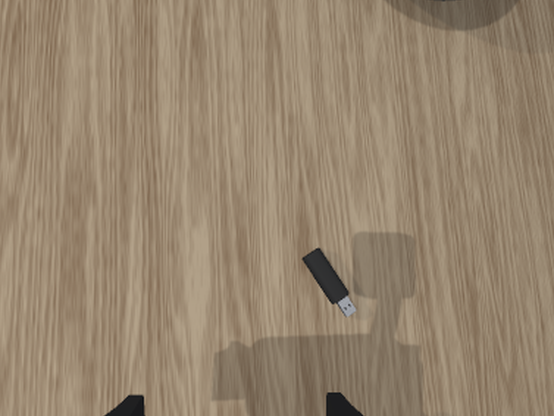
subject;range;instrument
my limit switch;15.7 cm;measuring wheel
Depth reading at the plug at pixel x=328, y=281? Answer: ~24 cm
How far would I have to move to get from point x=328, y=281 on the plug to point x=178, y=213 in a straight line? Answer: ~11.1 cm
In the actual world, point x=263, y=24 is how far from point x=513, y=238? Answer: ~24.8 cm
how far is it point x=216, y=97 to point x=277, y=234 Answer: ~10.8 cm
